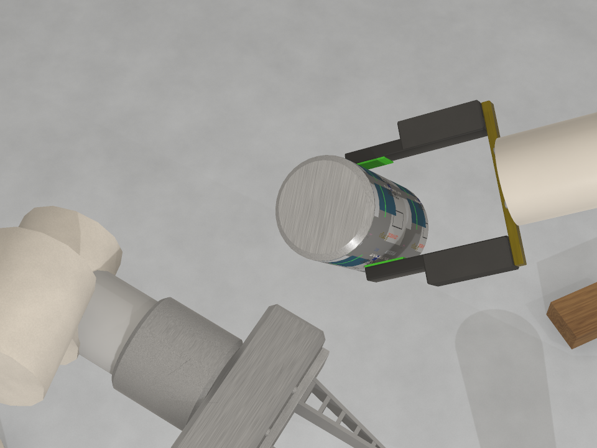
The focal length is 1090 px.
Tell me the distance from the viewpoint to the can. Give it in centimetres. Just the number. 66.1
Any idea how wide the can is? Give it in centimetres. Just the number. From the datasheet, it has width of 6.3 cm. 6.3
